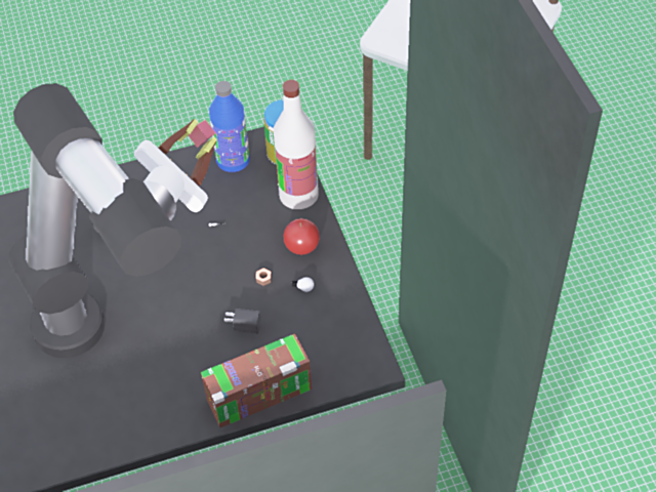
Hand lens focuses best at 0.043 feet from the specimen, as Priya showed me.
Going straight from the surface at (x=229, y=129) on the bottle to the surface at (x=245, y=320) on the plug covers 1.3 feet.
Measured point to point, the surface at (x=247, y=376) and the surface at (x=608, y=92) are 7 feet apart.
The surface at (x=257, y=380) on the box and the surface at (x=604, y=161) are 6.2 feet apart.
